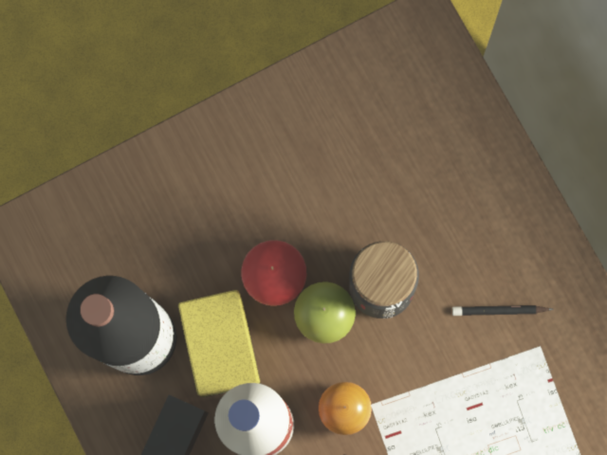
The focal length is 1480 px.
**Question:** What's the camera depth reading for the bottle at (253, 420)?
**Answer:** 142cm

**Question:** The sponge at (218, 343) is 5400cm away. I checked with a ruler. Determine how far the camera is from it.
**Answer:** Roughly 170cm. The 5400cm figure must have the wrong number or unit.

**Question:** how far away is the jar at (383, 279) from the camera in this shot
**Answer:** 162cm

